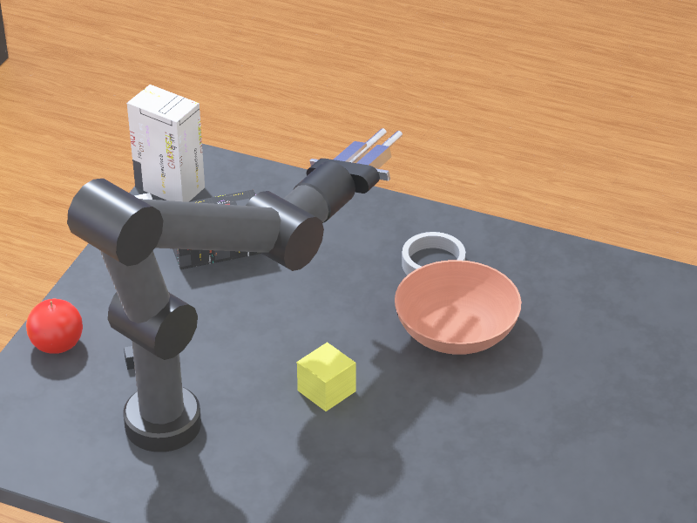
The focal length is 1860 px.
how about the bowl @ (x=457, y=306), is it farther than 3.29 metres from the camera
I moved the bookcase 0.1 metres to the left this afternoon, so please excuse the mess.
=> no
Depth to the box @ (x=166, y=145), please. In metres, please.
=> 2.8 metres
